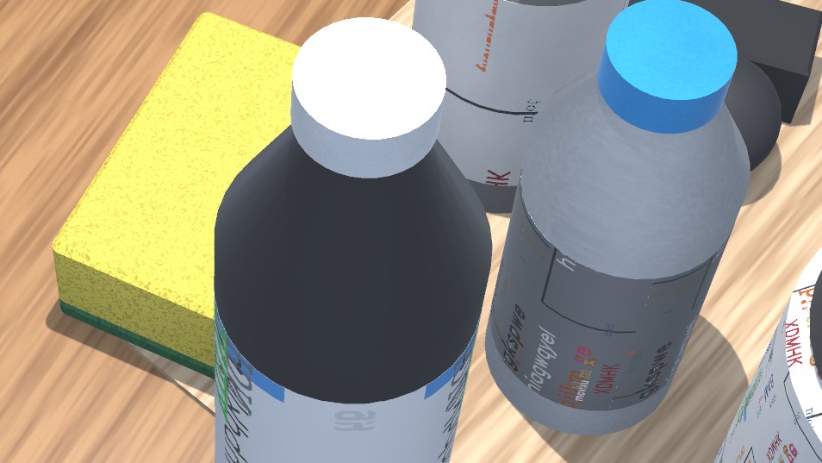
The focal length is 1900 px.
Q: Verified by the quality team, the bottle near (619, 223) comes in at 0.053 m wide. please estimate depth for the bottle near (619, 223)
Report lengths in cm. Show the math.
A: True span = 5.3 cm (from the question)
Opposite edges: (520, 177), (722, 254)
Apparent span = √((722 - 520)² + (254 - 177)²) = 216 px
Depth = focal length × true span / apparent span = 1900 × 5.3 / 216 = 46.6 cm
